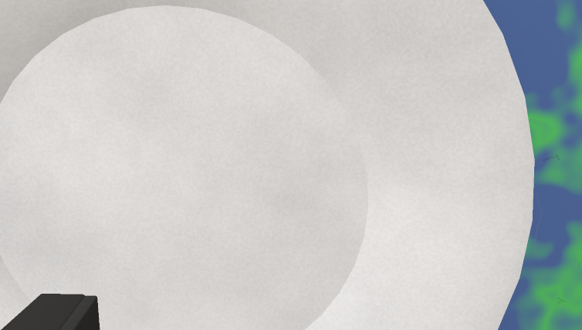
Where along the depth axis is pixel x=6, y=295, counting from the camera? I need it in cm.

16.3

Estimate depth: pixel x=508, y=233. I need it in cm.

14.9

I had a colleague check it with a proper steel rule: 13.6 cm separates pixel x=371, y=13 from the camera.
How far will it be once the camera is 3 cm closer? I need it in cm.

10.6

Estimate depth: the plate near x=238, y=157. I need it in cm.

15.3

